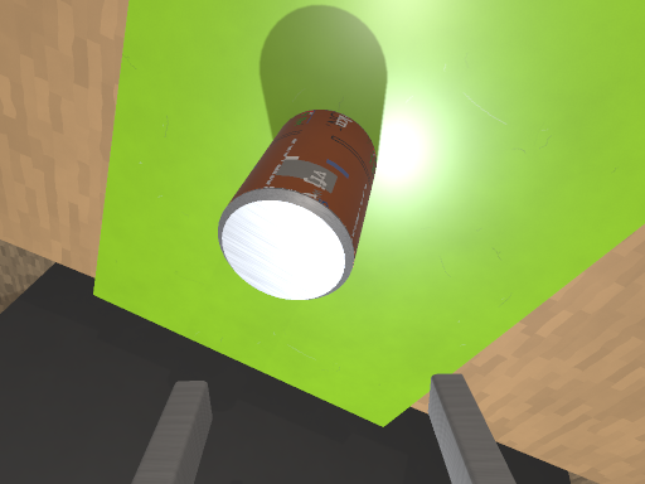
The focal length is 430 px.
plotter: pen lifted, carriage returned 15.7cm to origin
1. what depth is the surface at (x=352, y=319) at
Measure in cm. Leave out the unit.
40.5
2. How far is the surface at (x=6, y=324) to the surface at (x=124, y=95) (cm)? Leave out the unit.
53.1
